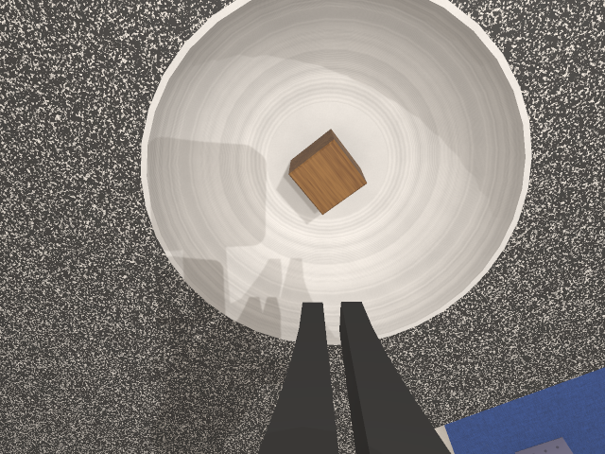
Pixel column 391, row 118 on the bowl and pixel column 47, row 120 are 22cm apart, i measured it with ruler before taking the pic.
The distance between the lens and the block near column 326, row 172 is 22cm.
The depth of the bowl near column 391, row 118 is 23cm.
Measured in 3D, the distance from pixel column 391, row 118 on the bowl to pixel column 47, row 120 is 22cm.
